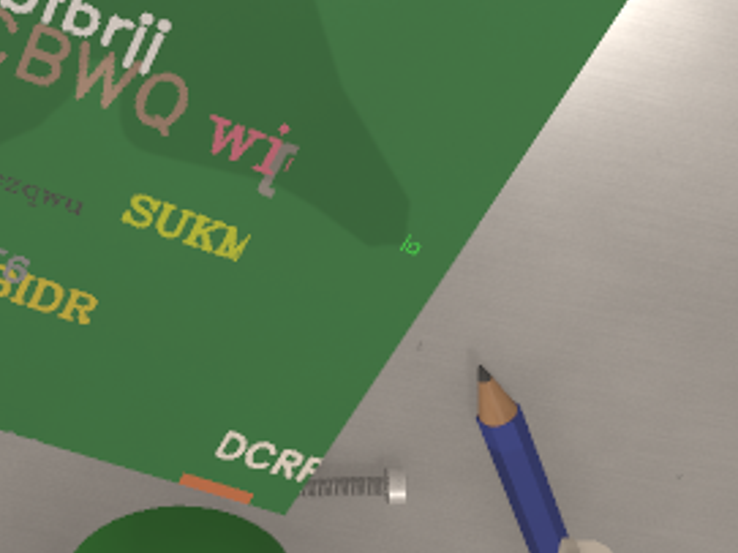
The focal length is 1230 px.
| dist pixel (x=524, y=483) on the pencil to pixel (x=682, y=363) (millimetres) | 39 |
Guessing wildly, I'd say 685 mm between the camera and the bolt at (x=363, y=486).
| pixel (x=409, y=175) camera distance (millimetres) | 188 |
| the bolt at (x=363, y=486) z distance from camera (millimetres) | 258 |
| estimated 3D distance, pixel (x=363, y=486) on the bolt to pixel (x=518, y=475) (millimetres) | 31 |
